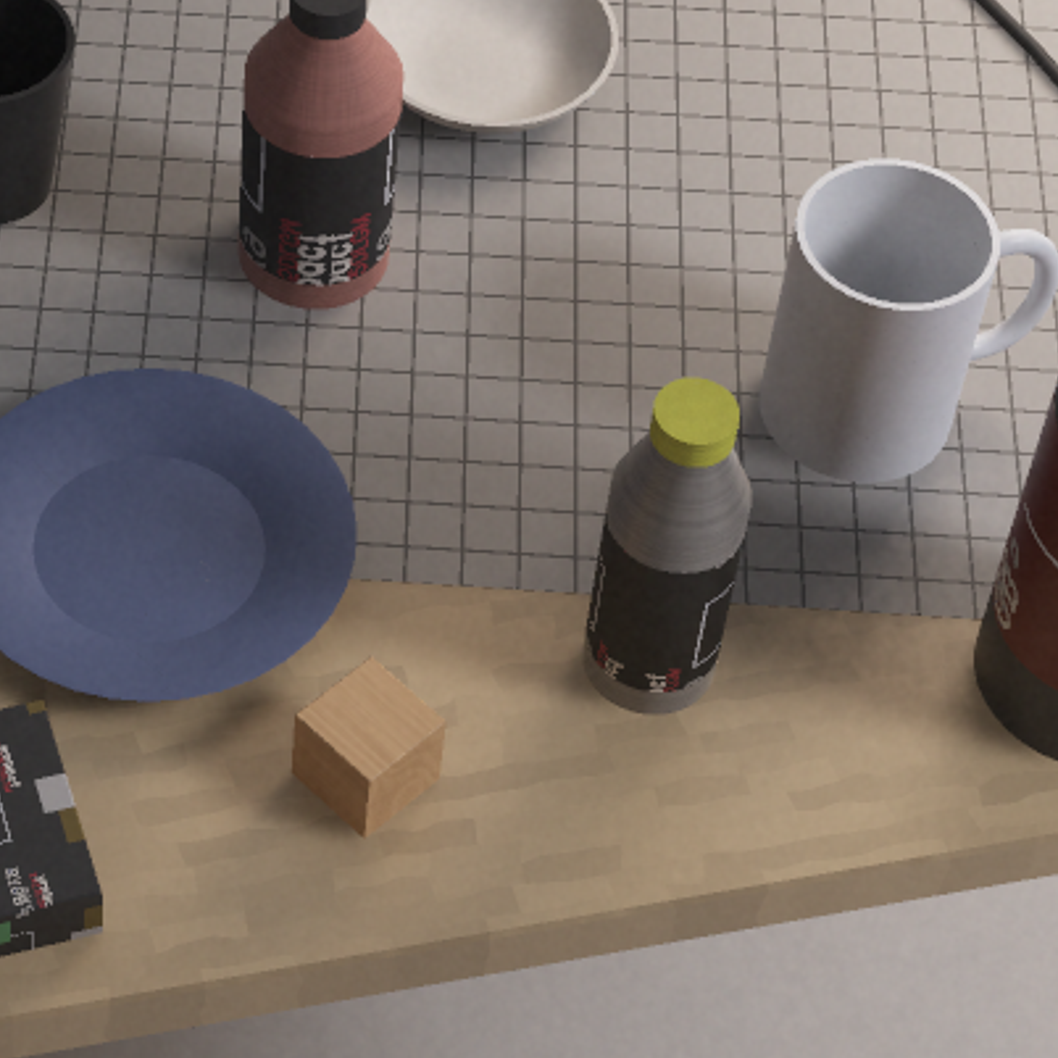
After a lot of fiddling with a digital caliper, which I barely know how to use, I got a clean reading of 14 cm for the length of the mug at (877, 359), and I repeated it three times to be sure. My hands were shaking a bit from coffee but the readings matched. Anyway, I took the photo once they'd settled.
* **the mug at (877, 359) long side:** 14 cm
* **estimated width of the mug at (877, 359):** 9 cm
